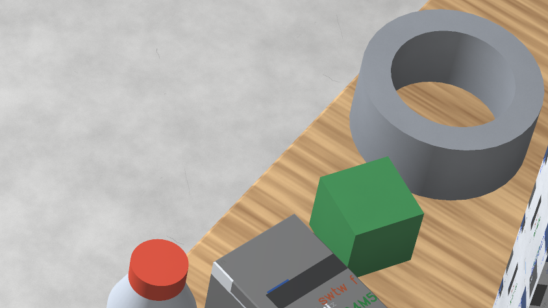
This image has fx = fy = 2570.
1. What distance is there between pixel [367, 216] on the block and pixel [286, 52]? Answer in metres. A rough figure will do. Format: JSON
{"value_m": 1.2}
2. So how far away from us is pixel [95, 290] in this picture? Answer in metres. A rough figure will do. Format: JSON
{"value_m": 2.5}
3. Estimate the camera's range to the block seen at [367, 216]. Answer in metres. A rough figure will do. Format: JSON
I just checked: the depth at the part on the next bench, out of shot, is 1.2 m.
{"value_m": 1.5}
